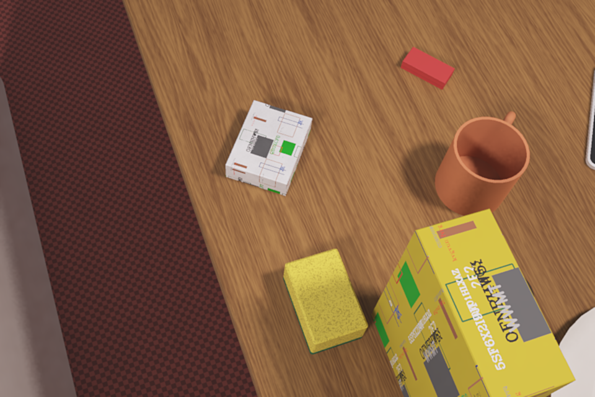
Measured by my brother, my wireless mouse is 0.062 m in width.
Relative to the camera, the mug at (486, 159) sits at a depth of 0.798 m.
